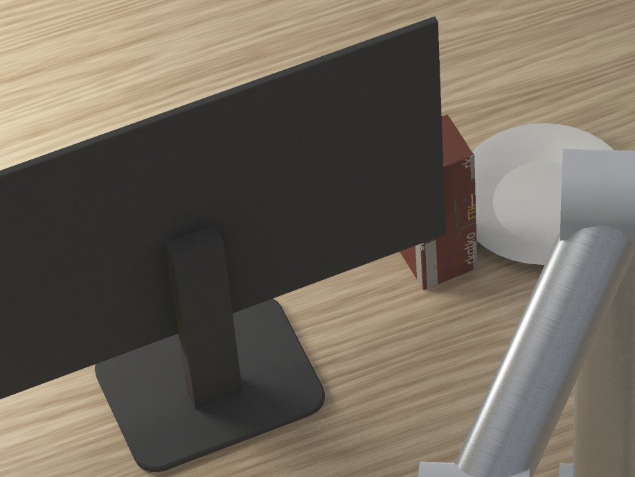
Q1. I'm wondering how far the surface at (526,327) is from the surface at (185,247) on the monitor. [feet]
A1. 2 ft

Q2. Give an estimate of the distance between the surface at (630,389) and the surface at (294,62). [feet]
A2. 3.1 ft

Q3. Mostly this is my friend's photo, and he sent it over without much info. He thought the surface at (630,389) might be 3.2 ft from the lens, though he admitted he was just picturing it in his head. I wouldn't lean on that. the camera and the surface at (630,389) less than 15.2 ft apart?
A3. yep

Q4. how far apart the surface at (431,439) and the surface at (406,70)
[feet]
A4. 1.5 ft

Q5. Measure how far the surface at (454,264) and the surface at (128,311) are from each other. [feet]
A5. 1.4 ft

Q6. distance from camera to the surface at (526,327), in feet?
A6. 9.2 ft

